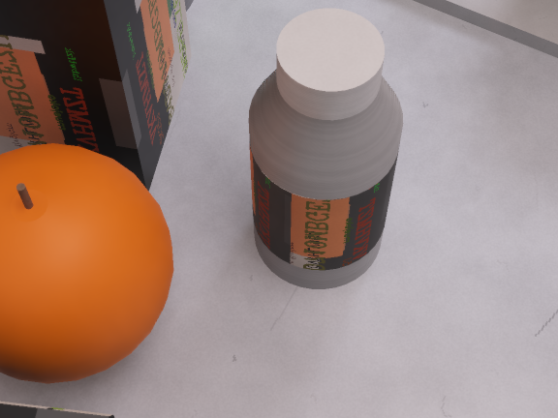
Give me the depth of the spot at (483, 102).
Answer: 381 mm
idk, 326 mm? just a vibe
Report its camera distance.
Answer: 381 mm
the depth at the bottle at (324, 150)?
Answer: 272 mm
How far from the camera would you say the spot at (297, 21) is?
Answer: 267 mm
